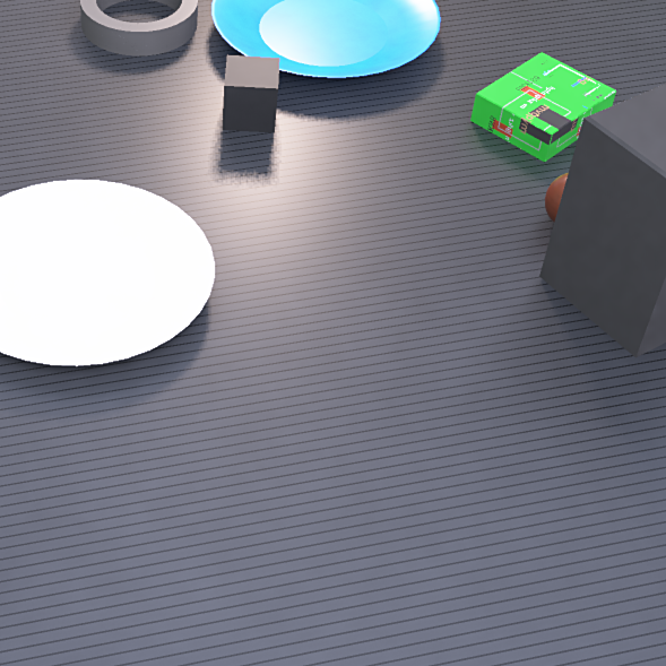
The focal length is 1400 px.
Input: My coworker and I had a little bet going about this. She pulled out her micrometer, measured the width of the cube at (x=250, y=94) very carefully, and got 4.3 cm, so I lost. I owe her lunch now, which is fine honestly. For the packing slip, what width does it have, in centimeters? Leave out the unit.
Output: 4.3
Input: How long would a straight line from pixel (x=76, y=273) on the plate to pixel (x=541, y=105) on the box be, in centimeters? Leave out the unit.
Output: 40.4
